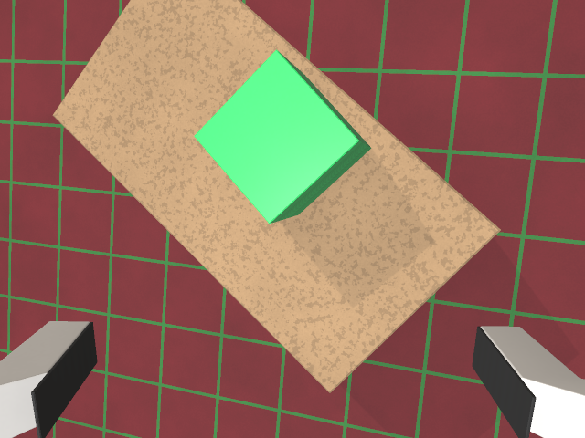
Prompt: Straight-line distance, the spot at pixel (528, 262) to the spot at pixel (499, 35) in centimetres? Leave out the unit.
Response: 12.3

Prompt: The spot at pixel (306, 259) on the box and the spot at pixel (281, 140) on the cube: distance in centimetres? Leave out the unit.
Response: 6.3

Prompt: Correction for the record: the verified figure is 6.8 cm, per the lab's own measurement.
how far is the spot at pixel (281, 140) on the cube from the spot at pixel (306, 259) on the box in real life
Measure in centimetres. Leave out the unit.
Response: 6.8

